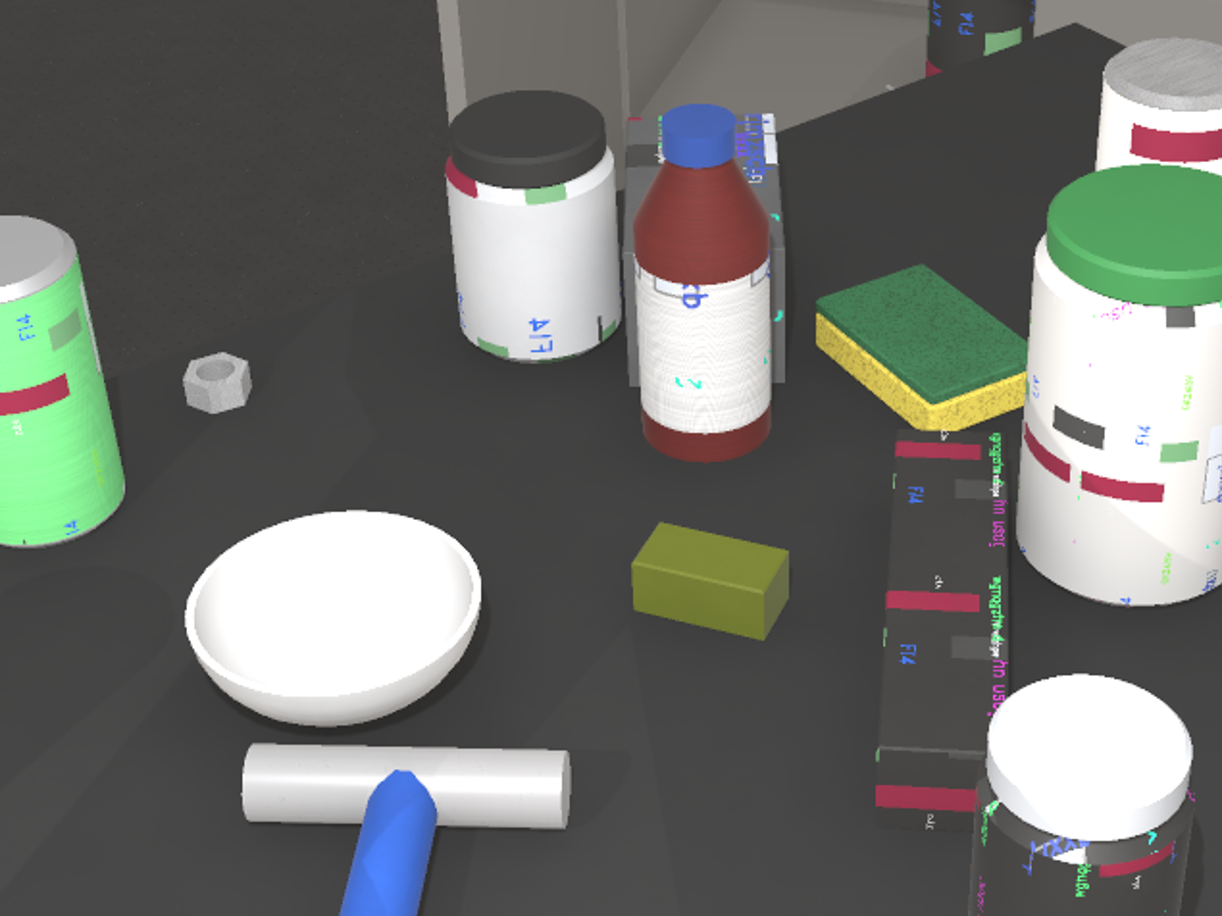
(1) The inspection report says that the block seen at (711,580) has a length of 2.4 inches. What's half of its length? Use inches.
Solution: 1.2 inches.
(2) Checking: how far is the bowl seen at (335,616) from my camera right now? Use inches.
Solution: Approximately 34.8 inches.
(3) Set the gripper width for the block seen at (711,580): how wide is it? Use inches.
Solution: Approximately 1.4 inches.
